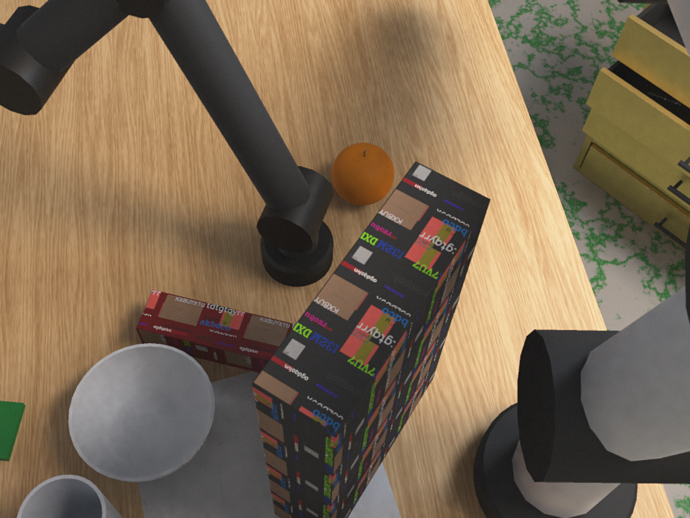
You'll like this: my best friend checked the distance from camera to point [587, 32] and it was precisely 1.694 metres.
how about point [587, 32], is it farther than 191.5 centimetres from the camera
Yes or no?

No

